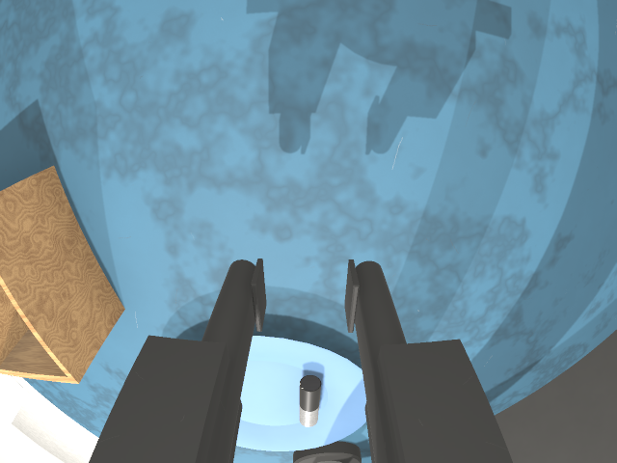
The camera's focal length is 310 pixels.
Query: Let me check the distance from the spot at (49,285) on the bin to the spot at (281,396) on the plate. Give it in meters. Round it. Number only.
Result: 0.22
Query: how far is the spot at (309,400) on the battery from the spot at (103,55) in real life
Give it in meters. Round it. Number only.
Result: 0.3
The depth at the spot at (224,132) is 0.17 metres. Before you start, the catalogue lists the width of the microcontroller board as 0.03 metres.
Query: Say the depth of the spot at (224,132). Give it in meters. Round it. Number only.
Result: 0.17
